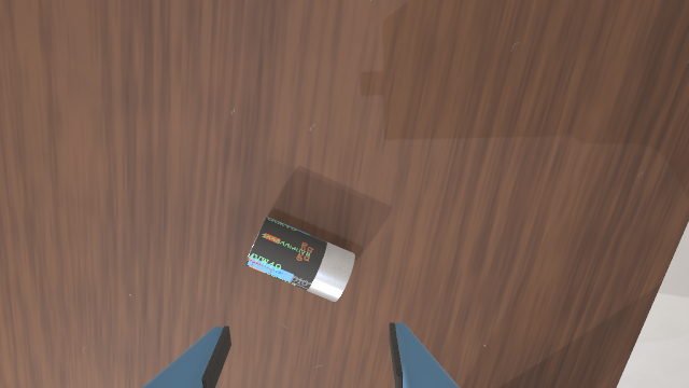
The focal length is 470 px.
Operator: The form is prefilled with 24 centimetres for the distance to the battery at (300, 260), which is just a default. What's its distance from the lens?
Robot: 28.1 centimetres from the camera.
